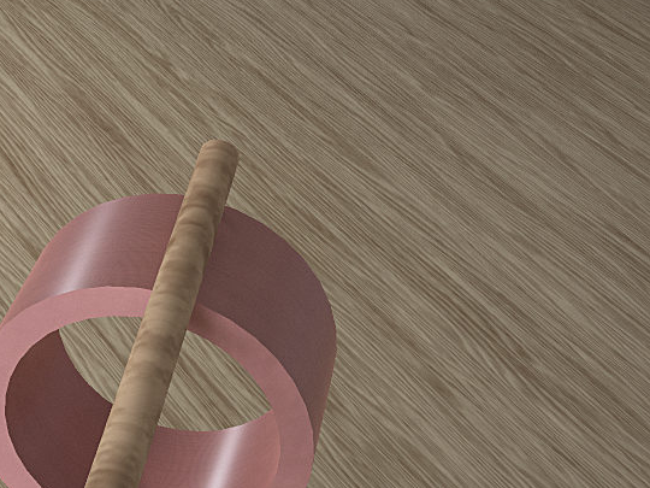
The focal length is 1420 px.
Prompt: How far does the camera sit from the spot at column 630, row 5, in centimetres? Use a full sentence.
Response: The spot at column 630, row 5 has a depth from the camera of 386 cm.

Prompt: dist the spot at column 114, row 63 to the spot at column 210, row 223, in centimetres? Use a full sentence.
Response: Measured in 3D, the distance from the spot at column 114, row 63 to the spot at column 210, row 223 is 268 cm.

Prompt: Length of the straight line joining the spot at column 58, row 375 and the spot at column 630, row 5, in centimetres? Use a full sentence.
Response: The vector from the spot at column 58, row 375 to the spot at column 630, row 5 has a length of 362 cm.

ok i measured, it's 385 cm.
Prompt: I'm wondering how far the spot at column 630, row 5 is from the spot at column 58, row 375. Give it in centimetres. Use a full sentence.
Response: The Euclidean distance from the spot at column 58, row 375 to the spot at column 630, row 5 measures 385 cm.

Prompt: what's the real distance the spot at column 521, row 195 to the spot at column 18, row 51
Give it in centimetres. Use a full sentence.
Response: The vector from the spot at column 521, row 195 to the spot at column 18, row 51 has a length of 115 cm.

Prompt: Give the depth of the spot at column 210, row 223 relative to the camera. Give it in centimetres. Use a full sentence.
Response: Relative to the camera, the spot at column 210, row 223 sits at a depth of 40 cm.

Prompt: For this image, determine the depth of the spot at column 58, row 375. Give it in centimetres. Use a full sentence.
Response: The depth at the spot at column 58, row 375 is 45 cm.

